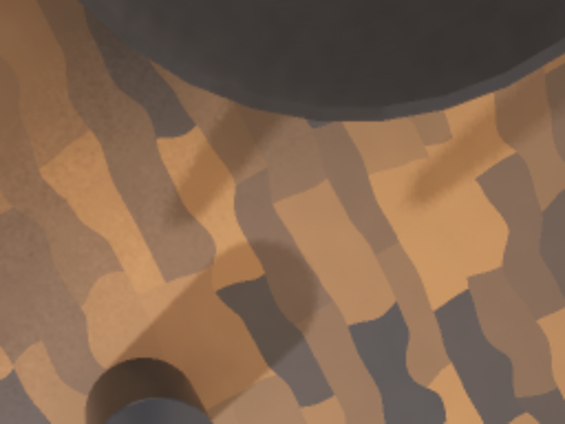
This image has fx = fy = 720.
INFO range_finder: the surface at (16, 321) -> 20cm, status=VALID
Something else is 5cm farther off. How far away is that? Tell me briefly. That would be 25cm.
